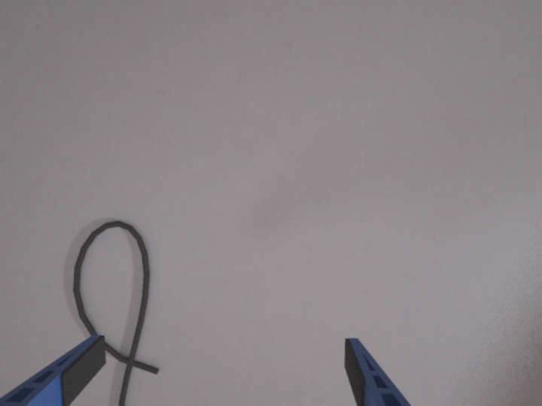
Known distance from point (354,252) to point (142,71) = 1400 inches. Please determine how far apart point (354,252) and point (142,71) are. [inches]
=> 1400 inches can't be right. It looks like about 7.9 inches.
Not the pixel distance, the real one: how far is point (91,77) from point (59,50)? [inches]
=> 1.1 inches
